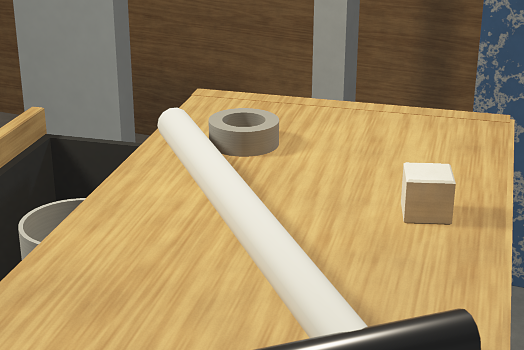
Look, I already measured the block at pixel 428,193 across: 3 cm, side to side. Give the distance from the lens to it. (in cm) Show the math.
True span = 3.0 cm, as given
Edges: (401, 192), (454, 194)
Span in pixels = √((454 - 401)² + (194 - 192)²) = 53 px
Focal length ≈ 950 px
Distance = focal length · true span / span in pixels = 950 · 3.0 / 53 = 53.8 cm
